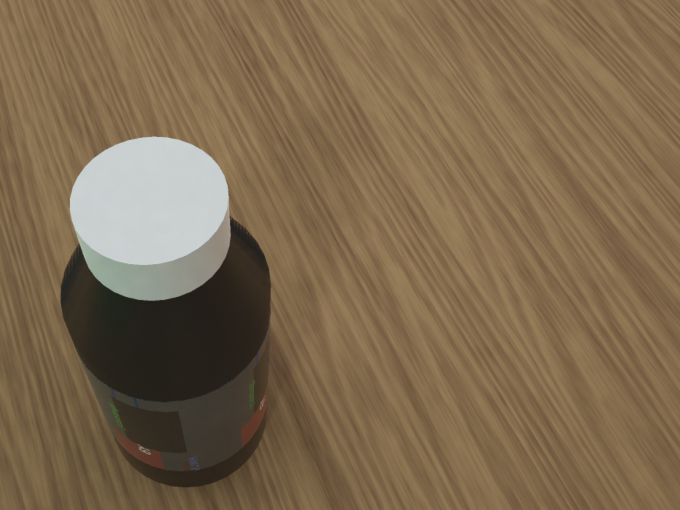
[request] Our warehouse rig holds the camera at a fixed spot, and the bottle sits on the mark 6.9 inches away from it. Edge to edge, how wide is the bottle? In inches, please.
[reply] 1.9 inches
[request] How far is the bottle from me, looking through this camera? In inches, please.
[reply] 6.9 inches
